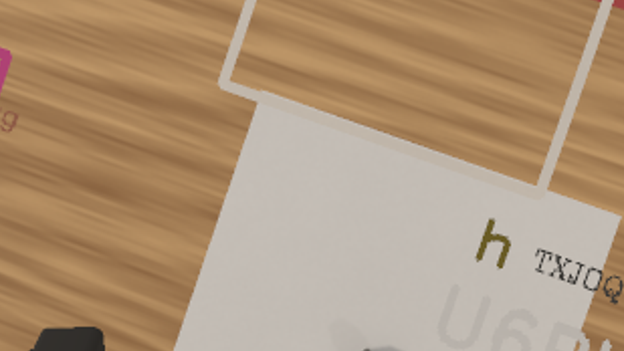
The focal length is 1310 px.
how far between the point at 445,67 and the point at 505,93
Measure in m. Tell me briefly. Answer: 0.009 metres or so.
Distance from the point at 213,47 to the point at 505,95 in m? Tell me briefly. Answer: About 0.043 metres apart.
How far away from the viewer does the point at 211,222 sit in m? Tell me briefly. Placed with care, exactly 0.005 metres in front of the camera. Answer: I think there's been a mix-up: it looks like 0.193 metres, not 0.005 metres.
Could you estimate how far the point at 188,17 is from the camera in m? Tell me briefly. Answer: Roughly 0.193 metres from the viewpoint.
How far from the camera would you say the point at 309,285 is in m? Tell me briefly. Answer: The depth is 0.191 metres.
